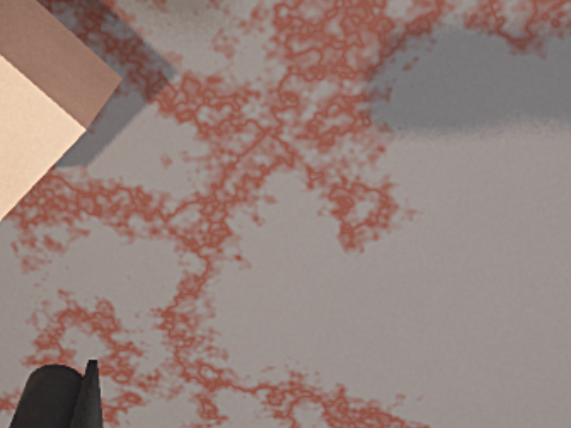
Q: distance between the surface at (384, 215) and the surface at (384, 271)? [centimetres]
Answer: 2 cm
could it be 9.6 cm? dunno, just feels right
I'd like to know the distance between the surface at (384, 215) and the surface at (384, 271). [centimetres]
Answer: 2 cm
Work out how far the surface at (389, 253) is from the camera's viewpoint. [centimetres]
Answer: 23.4 cm
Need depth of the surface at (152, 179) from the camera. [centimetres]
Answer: 22.3 cm
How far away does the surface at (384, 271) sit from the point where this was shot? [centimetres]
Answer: 23.7 cm
